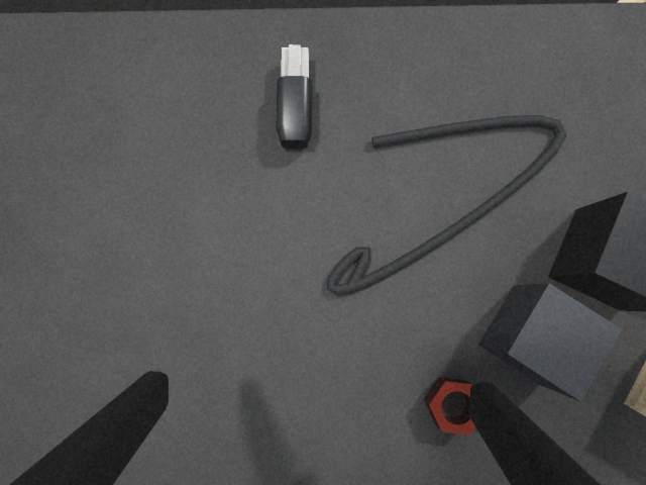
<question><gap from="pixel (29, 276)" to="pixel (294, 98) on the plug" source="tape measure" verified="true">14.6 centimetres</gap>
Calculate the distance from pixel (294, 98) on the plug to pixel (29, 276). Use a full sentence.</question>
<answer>The direct distance between pixel (294, 98) on the plug and pixel (29, 276) works out to 14.6 centimetres.</answer>
